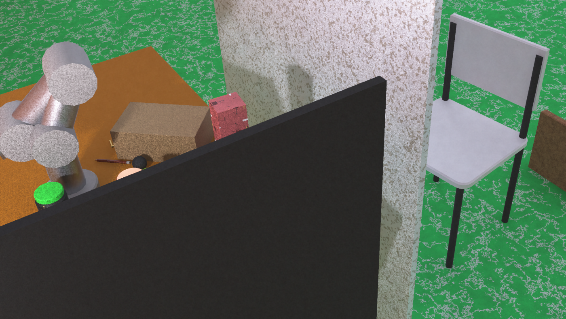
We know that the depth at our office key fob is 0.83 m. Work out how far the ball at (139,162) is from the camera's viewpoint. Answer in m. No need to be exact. 1.7 m
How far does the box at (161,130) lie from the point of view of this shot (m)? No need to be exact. 1.7 m
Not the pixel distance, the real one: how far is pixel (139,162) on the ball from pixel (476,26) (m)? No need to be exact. 1.4 m
